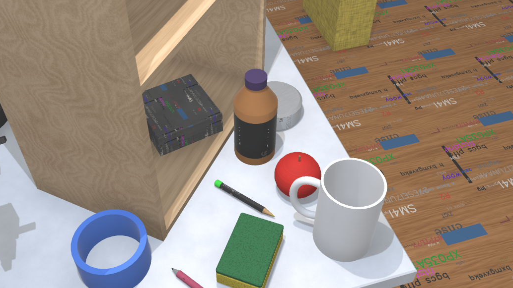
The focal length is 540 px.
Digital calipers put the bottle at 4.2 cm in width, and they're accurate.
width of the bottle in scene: 4.2 cm.
